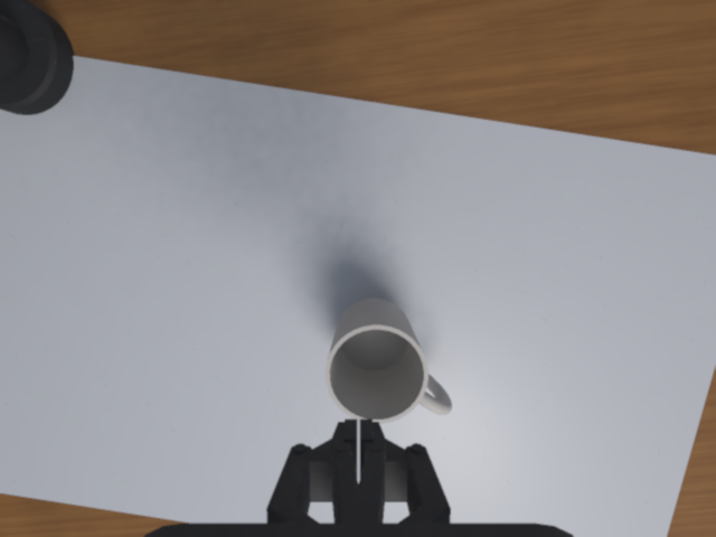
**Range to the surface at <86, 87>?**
0.314 meters

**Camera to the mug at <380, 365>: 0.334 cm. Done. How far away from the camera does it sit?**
It looks closer to 0.334 meters, so I'd double-check that 0.334 cm.

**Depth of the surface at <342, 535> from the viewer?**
0.088 meters

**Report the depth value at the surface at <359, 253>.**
0.327 meters

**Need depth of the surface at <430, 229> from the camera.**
0.323 meters

